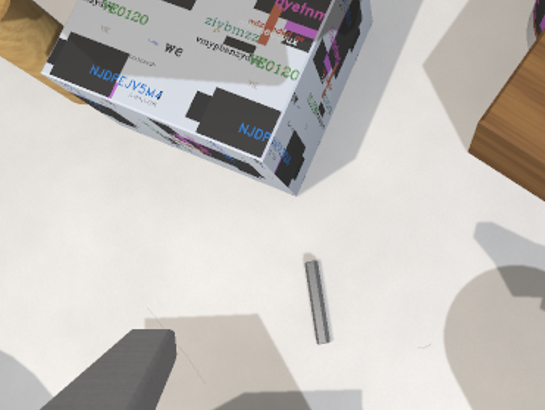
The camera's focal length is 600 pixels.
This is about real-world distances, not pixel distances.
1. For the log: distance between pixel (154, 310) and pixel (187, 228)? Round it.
4cm
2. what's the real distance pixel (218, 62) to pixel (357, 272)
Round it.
11cm
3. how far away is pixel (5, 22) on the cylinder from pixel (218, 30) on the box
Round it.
8cm
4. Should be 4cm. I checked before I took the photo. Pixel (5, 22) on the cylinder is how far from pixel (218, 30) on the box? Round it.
4cm
